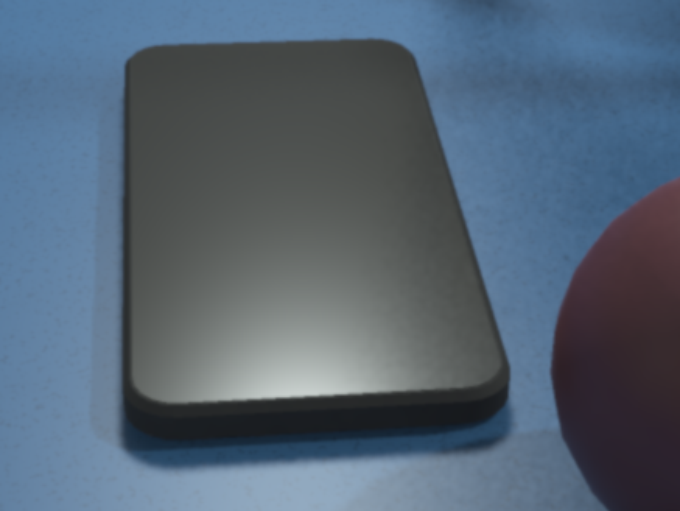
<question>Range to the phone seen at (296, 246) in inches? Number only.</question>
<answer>13.8</answer>
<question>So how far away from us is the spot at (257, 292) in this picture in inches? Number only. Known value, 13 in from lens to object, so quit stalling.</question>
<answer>13</answer>
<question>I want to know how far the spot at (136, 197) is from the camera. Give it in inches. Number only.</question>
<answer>14.1</answer>
